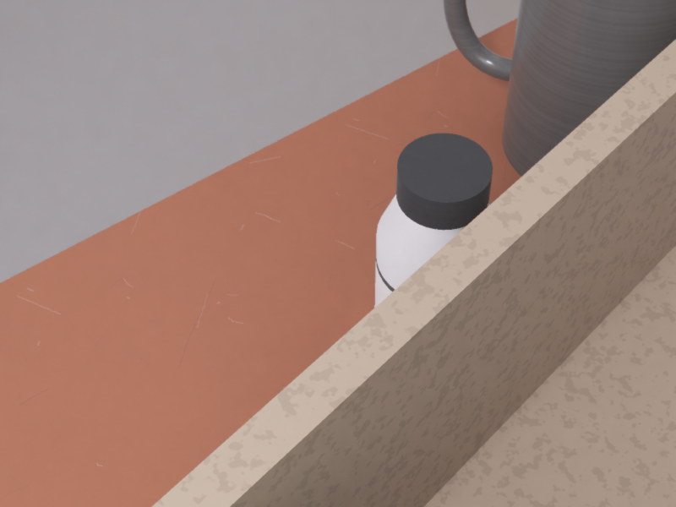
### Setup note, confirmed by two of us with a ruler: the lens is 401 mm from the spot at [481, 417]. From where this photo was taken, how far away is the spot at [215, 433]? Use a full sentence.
The spot at [215, 433] has a depth from the camera of 430 mm.

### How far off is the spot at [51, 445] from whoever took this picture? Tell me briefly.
The camera depth at the spot at [51, 445] is 428 mm.

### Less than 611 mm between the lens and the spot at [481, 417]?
Yes.

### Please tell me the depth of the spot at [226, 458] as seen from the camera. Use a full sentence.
The z-distance from the camera to the spot at [226, 458] is 289 mm.

